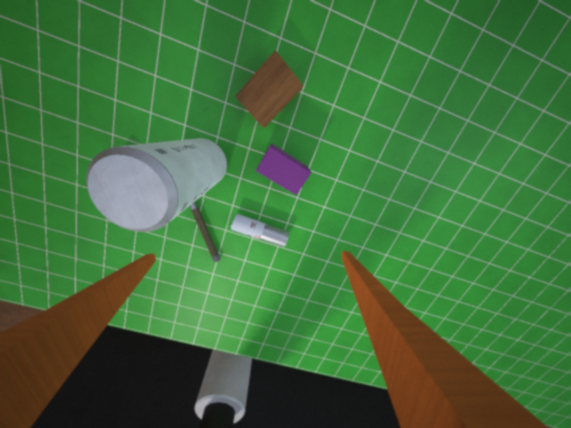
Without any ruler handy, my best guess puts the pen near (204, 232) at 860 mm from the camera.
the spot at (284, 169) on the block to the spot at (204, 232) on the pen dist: 134 mm
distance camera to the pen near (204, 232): 274 mm
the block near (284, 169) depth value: 217 mm
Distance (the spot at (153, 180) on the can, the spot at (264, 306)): 265 mm
